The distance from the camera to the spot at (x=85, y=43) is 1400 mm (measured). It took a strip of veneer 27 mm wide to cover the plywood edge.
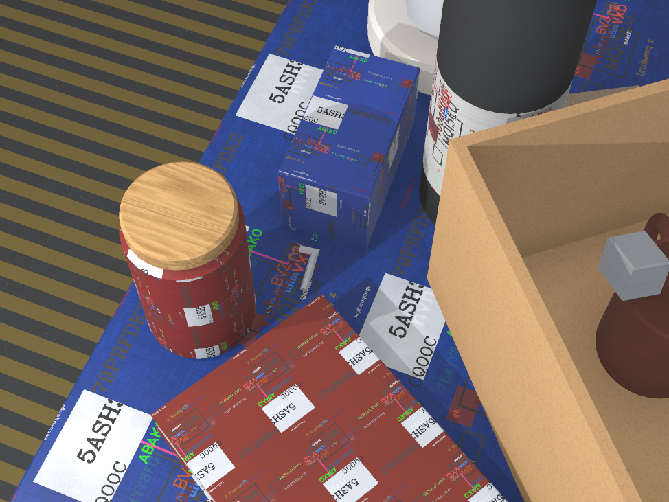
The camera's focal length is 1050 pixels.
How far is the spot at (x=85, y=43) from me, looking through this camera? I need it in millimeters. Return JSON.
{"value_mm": 1400}
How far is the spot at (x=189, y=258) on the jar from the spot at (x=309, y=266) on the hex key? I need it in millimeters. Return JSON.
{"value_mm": 133}
